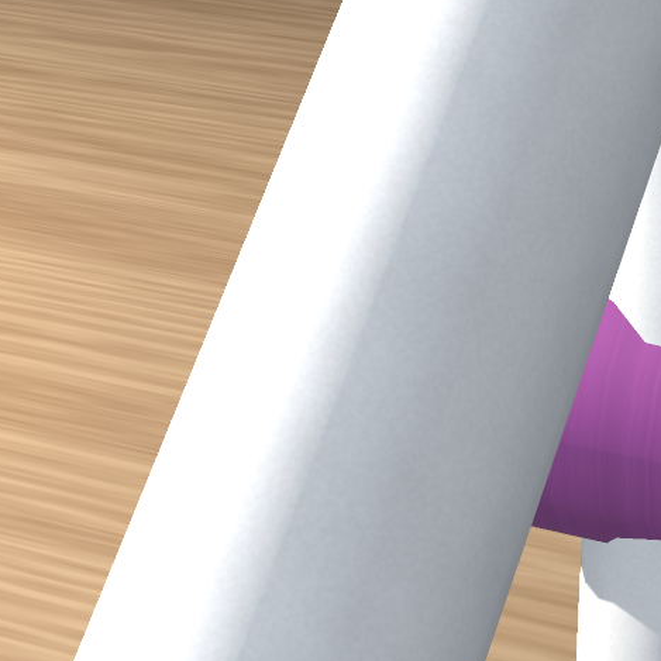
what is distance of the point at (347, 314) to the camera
26.6 centimeters.
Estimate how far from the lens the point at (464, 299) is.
26.7 centimeters.
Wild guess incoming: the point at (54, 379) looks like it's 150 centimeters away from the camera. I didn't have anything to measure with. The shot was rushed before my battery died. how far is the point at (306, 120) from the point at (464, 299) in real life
3.7 centimeters.
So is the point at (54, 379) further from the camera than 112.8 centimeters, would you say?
No.
